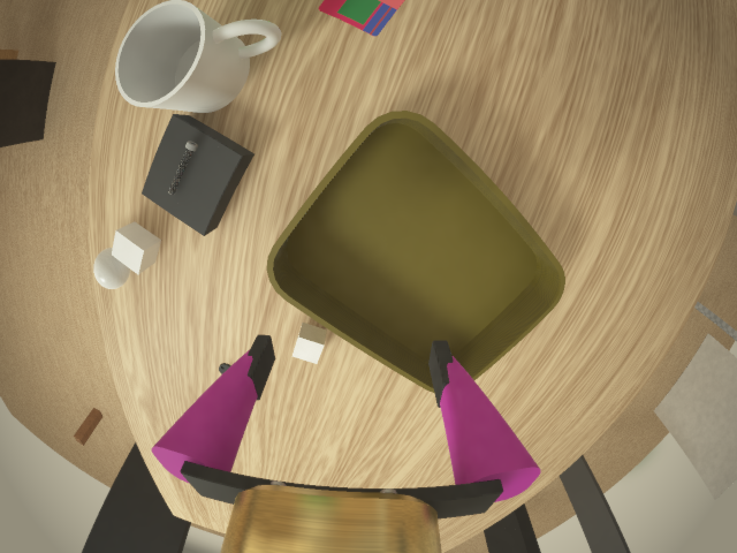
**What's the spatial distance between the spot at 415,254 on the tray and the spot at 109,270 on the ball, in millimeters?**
291 millimetres.

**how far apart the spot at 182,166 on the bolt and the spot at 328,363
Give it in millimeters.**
232 millimetres.

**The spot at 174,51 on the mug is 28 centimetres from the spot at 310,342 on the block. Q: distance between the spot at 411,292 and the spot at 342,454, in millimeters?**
273 millimetres.

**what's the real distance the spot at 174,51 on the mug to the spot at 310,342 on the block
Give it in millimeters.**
280 millimetres.

